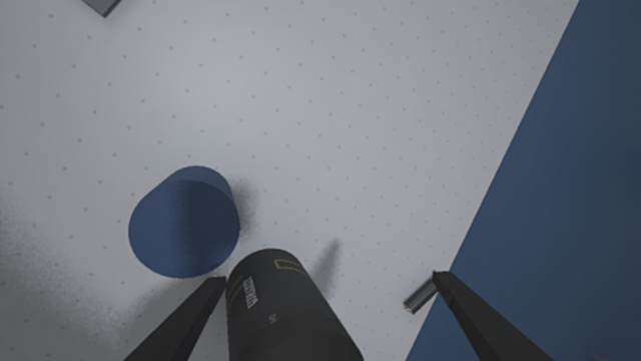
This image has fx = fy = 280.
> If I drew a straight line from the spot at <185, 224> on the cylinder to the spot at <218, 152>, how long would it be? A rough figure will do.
It comes to 3 in.
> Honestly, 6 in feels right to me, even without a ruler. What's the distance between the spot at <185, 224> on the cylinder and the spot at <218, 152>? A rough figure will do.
roughly 3 in
